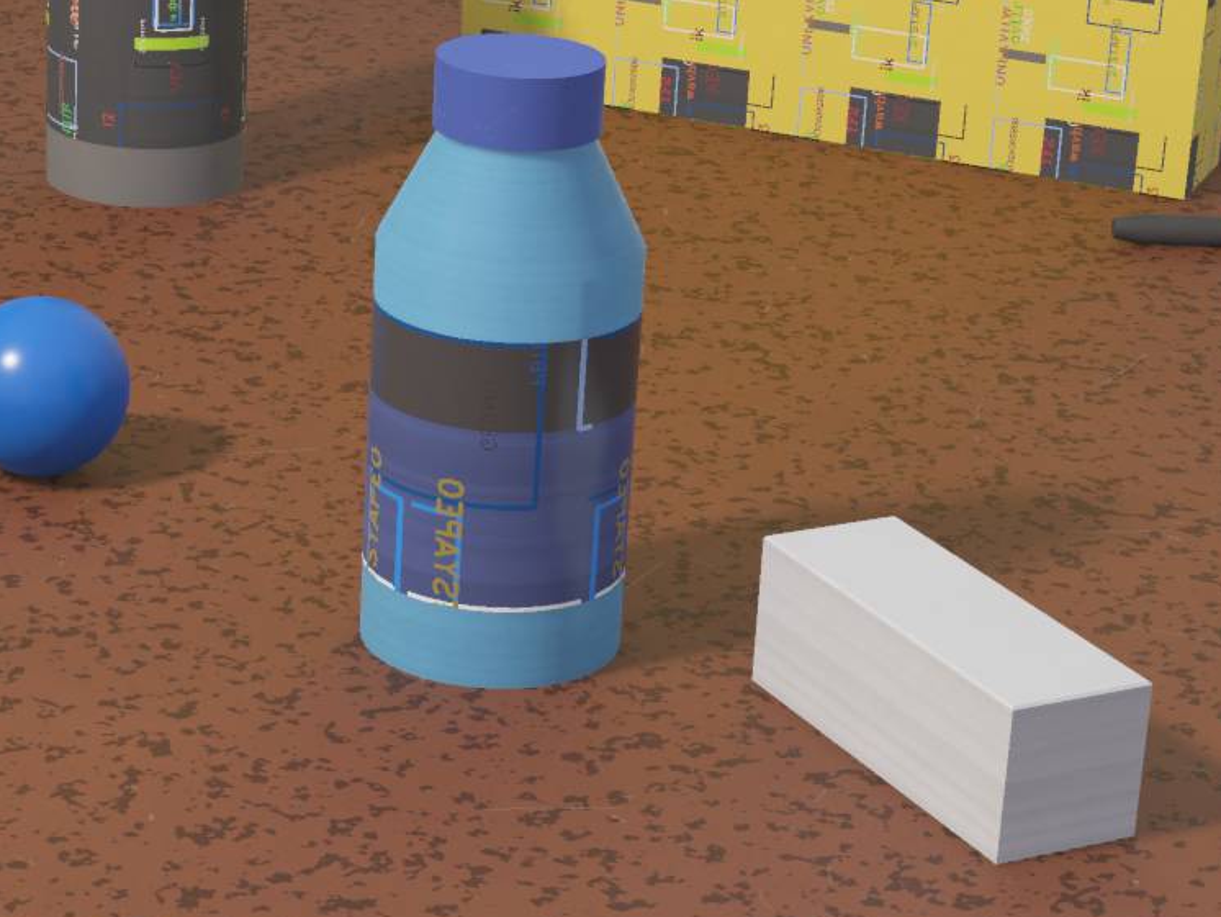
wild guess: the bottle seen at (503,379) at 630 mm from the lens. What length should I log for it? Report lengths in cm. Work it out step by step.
Depth ≈ 68.1 cm
Edges: (485, 686), (522, 35)
Size in pixels = √((522 - 485)² + (686 - 35)²) = 652 px
Focal length ≈ 3820 px
Physical size = depth × size in pixels / focal length = 68.1 × 652 / 3820 = 11.6 cm
